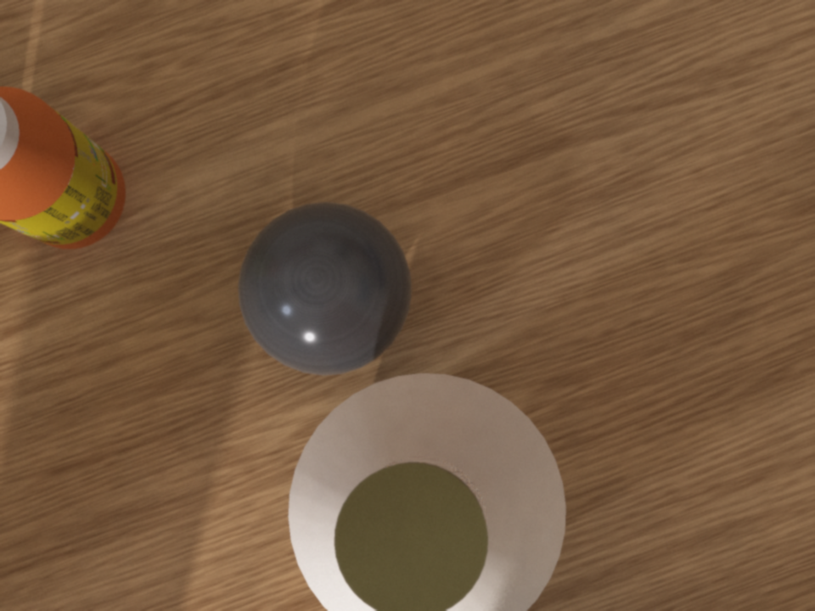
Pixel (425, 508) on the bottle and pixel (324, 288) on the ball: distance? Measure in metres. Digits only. 0.248
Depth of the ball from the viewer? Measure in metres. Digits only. 0.522
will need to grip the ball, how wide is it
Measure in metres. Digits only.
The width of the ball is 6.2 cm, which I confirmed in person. 0.062
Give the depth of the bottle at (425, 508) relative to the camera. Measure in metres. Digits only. 0.268
